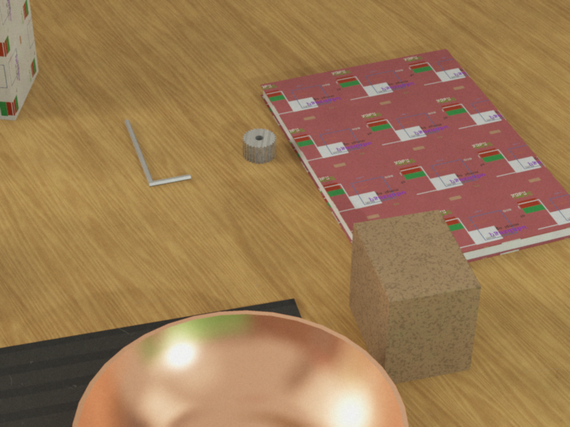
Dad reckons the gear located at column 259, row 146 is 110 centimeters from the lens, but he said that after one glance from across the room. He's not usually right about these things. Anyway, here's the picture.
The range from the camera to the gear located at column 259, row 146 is 98 centimeters.
